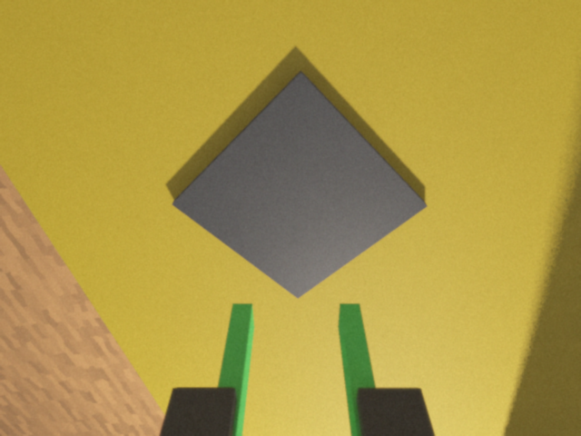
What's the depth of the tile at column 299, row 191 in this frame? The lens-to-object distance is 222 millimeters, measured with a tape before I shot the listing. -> The camera is 222 millimeters from the tile at column 299, row 191.
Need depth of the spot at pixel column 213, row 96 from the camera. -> It's 199 millimeters away.
